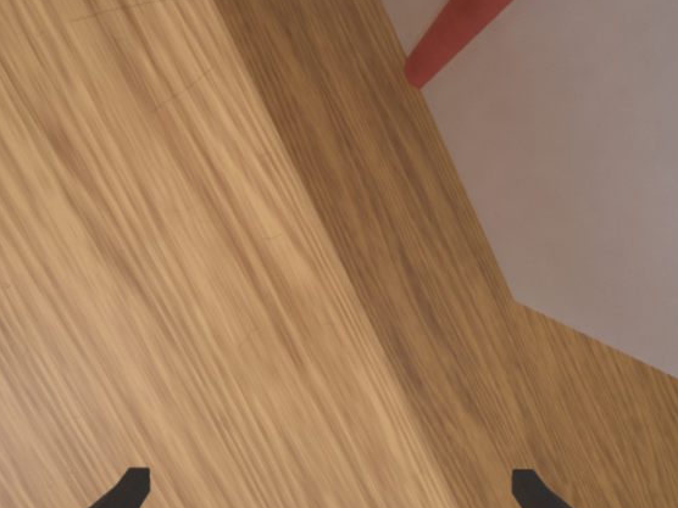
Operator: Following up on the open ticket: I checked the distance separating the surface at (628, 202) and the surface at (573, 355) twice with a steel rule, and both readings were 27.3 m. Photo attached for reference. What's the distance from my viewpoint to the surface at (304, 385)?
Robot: ~6.8 inches
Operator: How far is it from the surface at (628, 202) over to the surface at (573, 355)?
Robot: Roughly 27.3 inches. The 27.3 m figure must have the wrong number or unit.
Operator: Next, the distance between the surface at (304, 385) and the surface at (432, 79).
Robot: ~35.5 inches
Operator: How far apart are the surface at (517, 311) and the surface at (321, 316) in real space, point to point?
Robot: ~41.2 inches
